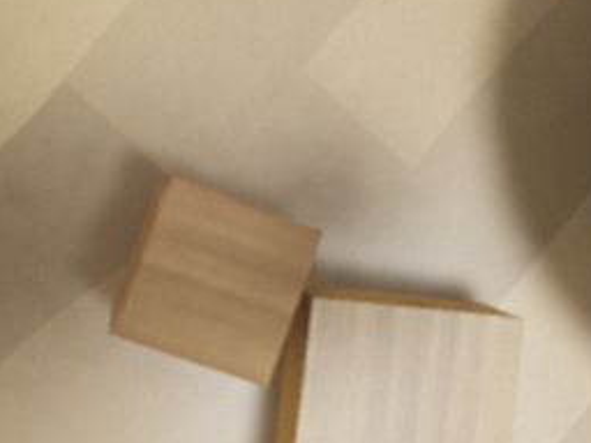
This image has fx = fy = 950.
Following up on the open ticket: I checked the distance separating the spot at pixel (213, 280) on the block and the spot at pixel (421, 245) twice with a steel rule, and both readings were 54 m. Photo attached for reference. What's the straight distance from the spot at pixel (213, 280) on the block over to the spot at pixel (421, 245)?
I think there's been a mix-up: it looks like 54 mm, not 54 m.
